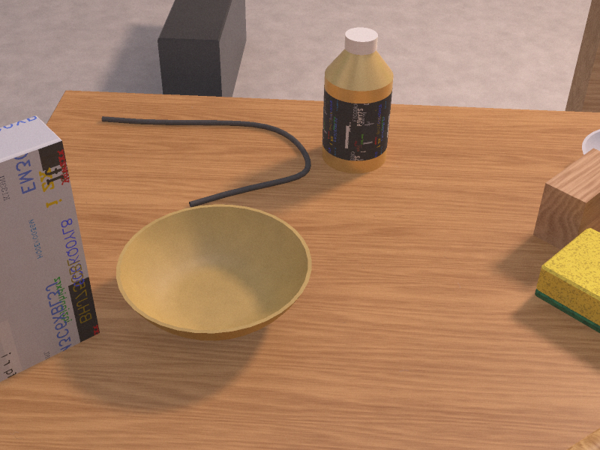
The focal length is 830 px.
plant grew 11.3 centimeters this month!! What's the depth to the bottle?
77.2 centimeters
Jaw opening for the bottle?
6.3 centimeters
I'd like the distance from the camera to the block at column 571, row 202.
70.2 centimeters
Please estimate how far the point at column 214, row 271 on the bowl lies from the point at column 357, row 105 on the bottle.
20.8 centimeters
